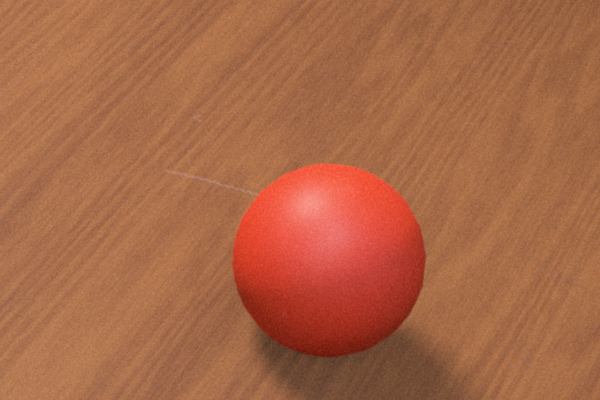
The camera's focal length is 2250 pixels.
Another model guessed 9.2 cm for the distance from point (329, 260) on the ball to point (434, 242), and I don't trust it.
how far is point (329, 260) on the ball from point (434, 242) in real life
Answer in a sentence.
I get 8 cm.

